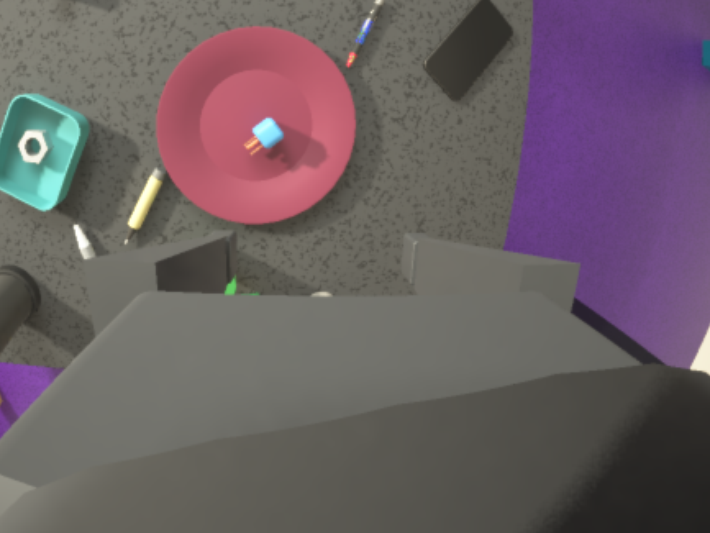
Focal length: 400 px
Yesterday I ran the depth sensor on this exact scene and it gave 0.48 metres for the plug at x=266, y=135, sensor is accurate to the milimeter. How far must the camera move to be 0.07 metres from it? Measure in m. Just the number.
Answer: 0.41
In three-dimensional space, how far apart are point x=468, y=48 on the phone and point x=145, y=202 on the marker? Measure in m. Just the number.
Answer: 0.541
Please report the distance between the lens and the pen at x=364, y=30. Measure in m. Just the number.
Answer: 0.491
